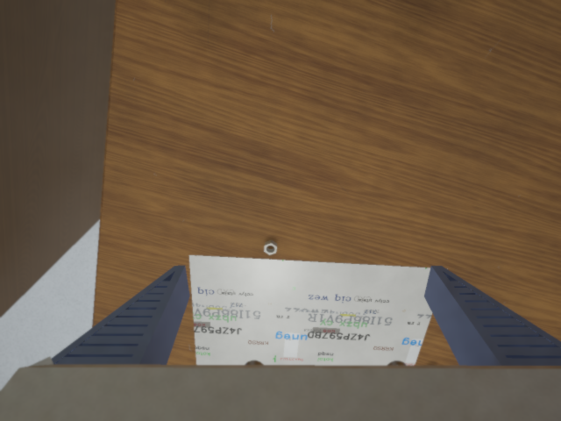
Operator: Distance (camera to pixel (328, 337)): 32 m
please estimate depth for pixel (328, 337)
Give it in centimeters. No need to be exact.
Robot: That 32 m doesn't fit this picture. I'd estimate 32 centimeters.
